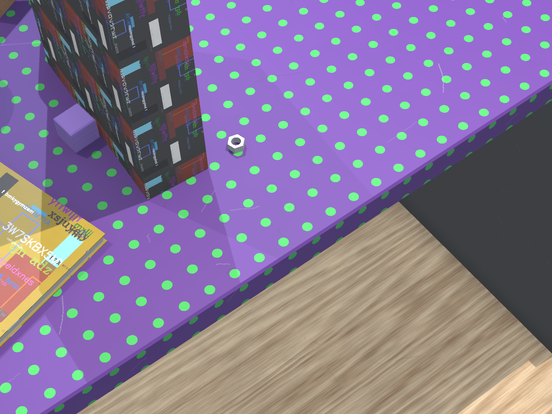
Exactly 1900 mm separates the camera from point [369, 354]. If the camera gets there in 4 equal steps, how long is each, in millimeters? It works out to 475 mm.
